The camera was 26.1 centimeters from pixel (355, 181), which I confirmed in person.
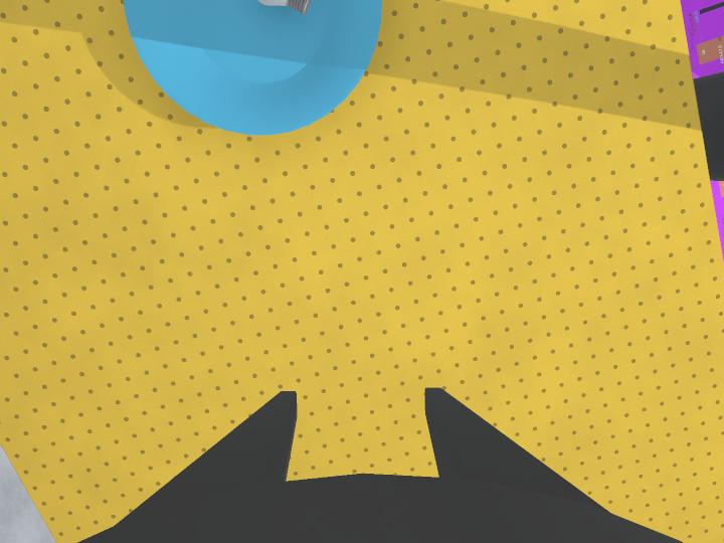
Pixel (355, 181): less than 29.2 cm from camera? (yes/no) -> yes
